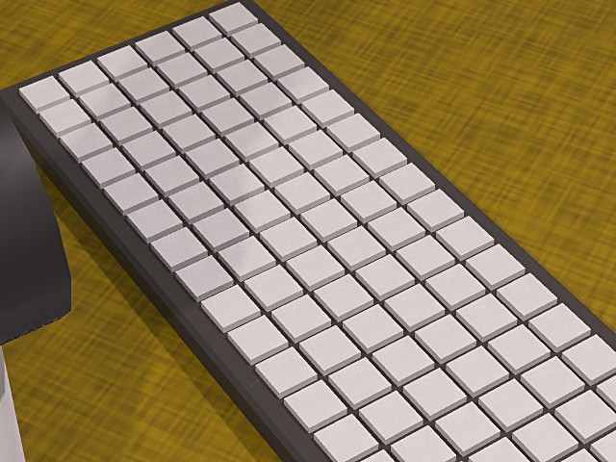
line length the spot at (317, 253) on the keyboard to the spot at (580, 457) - 13.4 cm.
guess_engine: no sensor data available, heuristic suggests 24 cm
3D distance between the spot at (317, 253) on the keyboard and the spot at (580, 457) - 13.4 cm.
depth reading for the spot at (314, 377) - 59.1 cm.
